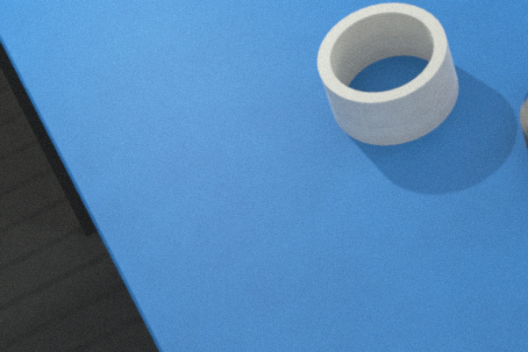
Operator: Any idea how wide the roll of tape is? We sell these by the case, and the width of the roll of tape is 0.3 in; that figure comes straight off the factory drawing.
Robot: I think there's been a mix-up: it looks like 0.3 ft, not 0.3 in.
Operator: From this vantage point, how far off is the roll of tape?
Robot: 5.3 ft.
